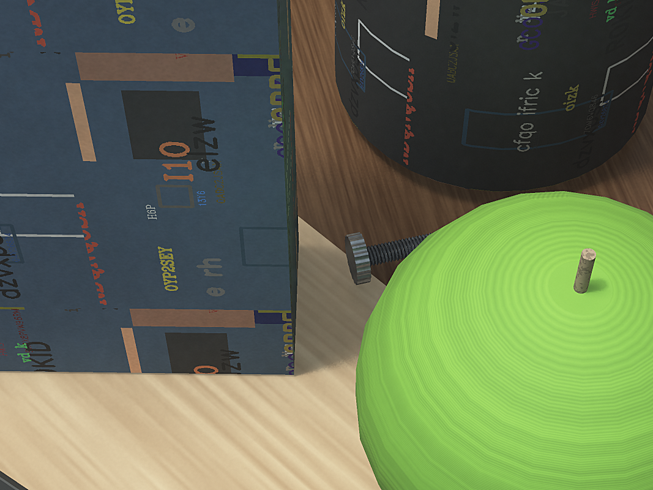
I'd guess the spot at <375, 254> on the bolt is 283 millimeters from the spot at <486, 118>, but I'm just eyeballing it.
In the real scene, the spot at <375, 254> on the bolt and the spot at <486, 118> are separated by 41 millimeters, point to point.
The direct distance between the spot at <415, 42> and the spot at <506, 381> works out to 99 millimeters.
